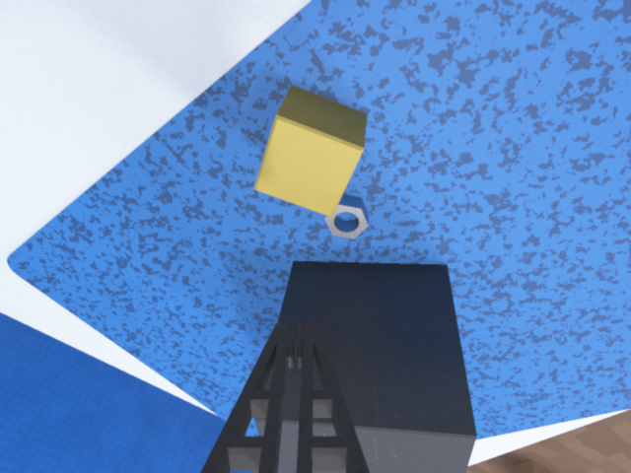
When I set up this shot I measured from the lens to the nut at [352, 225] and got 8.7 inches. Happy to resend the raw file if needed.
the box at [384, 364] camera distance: 7.4 inches
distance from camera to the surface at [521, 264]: 9 inches
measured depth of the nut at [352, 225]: 8.7 inches
